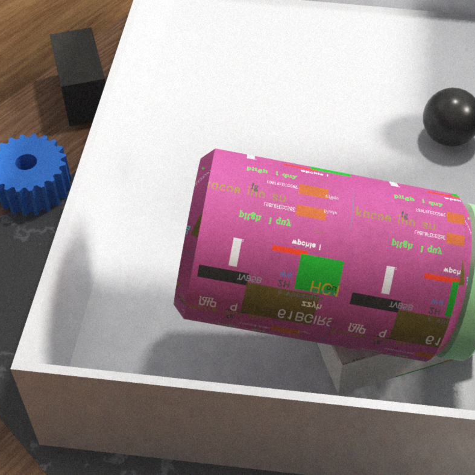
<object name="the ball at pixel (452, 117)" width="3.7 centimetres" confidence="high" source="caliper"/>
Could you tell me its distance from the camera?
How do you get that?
Actual size: about 3.7 cm (as stated)
Edges: (431, 138), (473, 96)
Size in the image = sqrt((473 - 431)^2 + (138 - 96)^2) = 59 px
Focal length: about 990 px
Depth = focal length * actual size / size in the image = 990 * 3.7 / 59 = 62.1 cm
